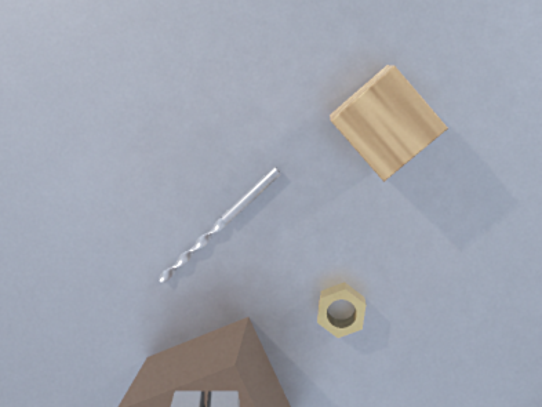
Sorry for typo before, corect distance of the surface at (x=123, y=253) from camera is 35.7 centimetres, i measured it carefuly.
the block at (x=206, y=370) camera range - 31 centimetres
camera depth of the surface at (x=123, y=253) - 35.7 centimetres
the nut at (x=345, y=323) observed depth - 35 centimetres
